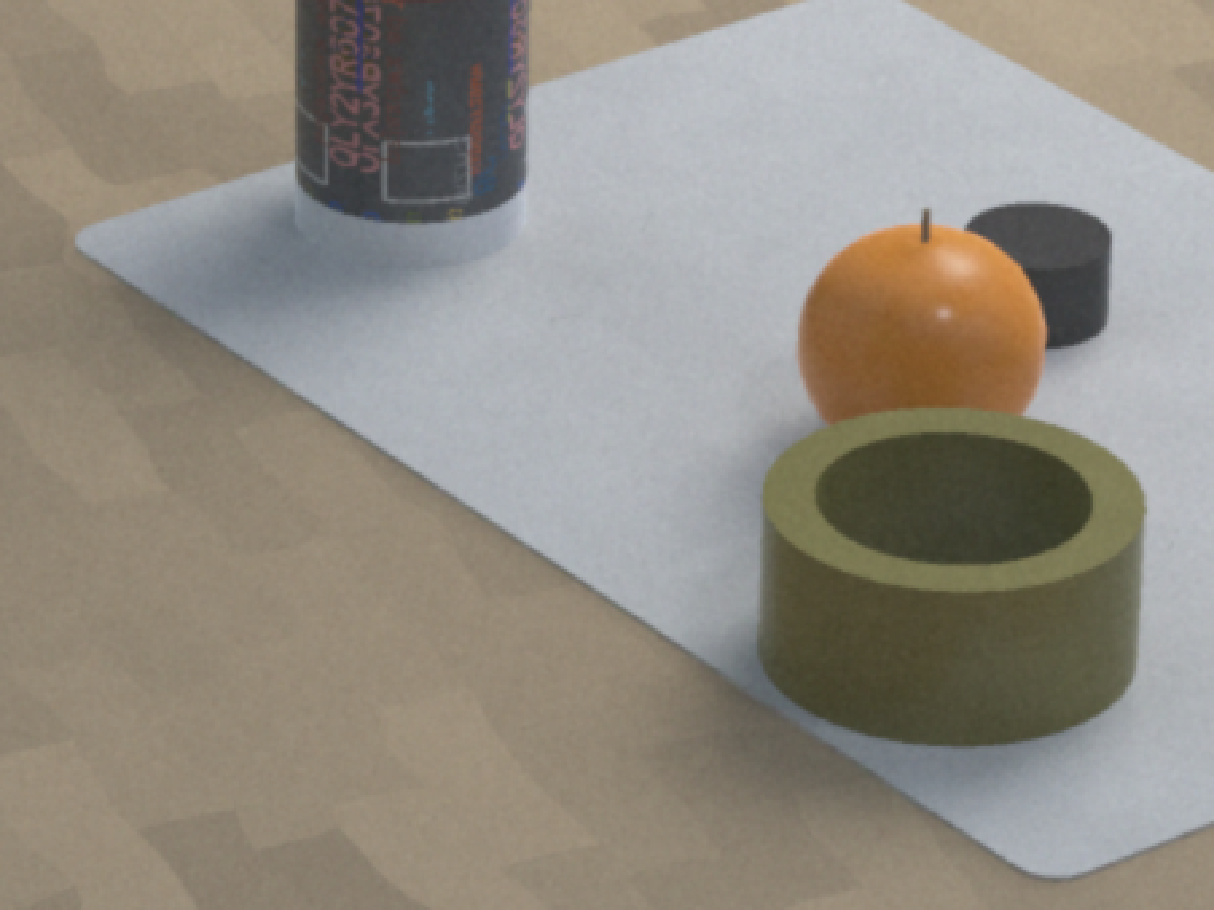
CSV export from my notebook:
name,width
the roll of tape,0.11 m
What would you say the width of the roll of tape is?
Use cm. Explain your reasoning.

Physical size = 11.0 cm (given)
No estimate is needed, so the answer is 11.0 cm.
